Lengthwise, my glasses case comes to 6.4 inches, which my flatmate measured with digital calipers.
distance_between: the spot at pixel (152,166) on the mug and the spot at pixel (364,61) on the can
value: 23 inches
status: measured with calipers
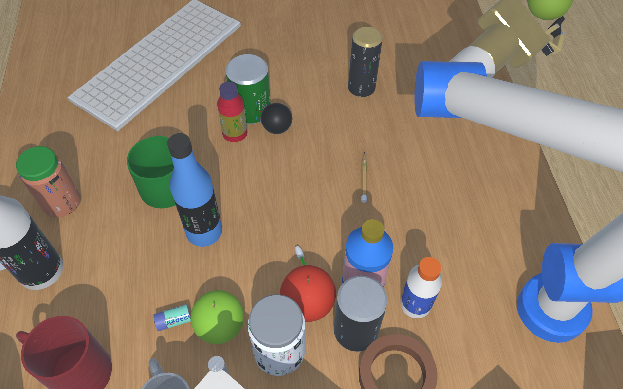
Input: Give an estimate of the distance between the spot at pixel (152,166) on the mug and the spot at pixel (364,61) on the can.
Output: 23 inches.
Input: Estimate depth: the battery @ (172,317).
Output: 46.6 inches.
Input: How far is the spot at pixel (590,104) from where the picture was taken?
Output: 33.7 inches.
